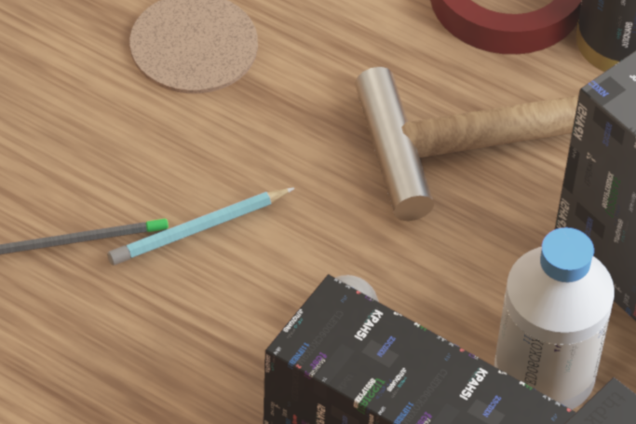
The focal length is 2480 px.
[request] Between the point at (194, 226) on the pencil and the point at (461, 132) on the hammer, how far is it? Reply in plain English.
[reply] Measured in 3D, the distance from the point at (461, 132) on the hammer to the point at (194, 226) on the pencil is 19 centimetres.
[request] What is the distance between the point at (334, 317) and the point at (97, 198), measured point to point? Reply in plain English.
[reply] The distance from the point at (334, 317) to the point at (97, 198) is 23 centimetres.
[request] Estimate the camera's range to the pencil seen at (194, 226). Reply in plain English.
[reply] The z-distance from the camera to the pencil seen at (194, 226) is 160 centimetres.
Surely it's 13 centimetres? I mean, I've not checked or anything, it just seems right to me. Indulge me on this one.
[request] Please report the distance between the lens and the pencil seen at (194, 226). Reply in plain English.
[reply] The depth of the pencil seen at (194, 226) is 160 centimetres.
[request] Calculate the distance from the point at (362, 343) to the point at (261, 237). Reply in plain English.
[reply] A straight line from the point at (362, 343) to the point at (261, 237) would be 18 centimetres long.
